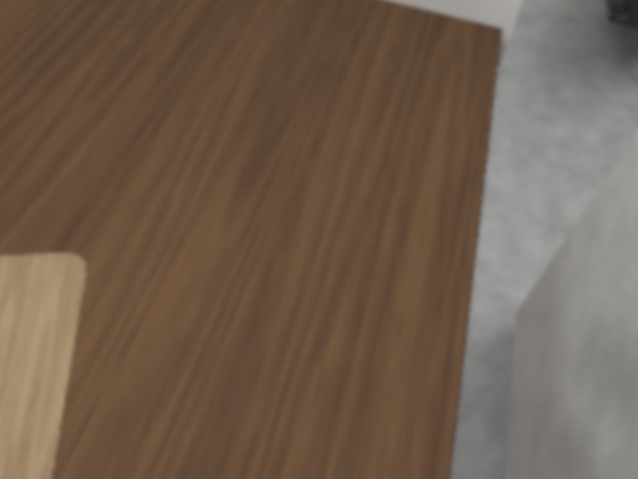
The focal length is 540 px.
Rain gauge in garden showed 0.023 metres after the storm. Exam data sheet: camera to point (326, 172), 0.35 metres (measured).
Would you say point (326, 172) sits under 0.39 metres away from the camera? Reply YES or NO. YES.
